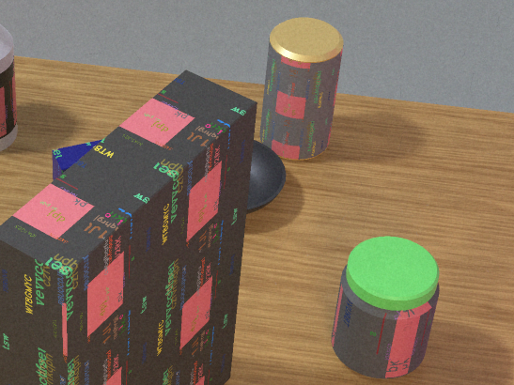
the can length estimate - 13.2cm
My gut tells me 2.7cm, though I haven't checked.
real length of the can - 13.2cm
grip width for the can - 6.4cm
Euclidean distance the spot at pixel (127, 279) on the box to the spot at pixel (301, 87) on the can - 43.6cm
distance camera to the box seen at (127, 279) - 93.2cm
